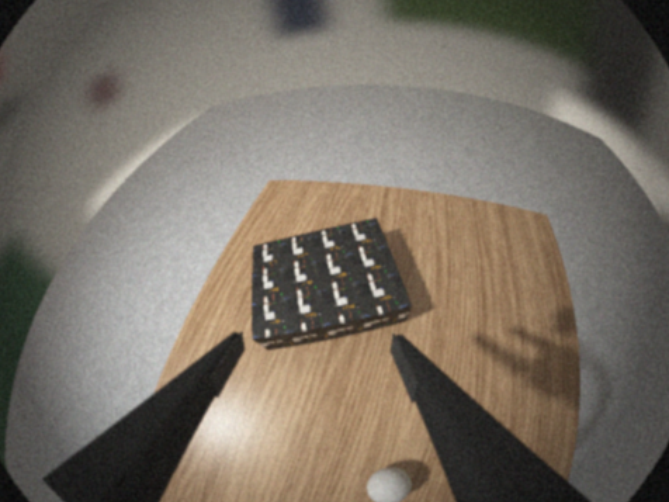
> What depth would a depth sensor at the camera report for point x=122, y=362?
The depth is 110.9cm.
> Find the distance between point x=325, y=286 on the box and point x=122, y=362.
Looks like 181.6cm.
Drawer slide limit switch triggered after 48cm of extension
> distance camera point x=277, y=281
The camera is 37cm from point x=277, y=281.
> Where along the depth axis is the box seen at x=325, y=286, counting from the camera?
I'd say 35.5cm.
